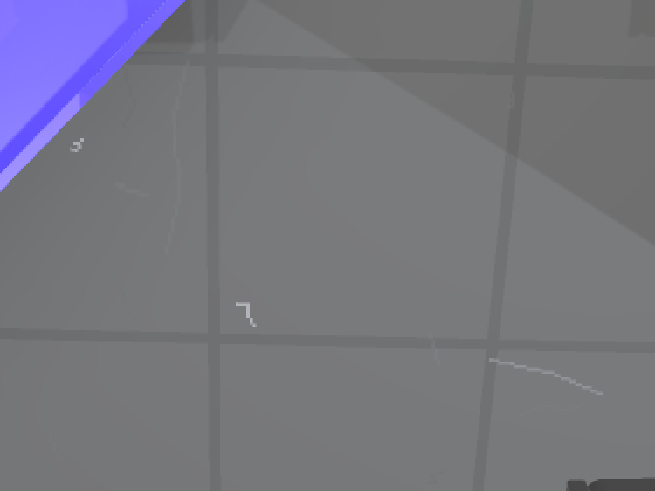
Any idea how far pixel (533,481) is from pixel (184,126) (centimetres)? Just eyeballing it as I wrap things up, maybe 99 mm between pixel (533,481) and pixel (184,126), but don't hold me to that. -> Estimated: 11.1 cm.
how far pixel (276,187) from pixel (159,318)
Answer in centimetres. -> Roughly 3.8 cm in a straight line.
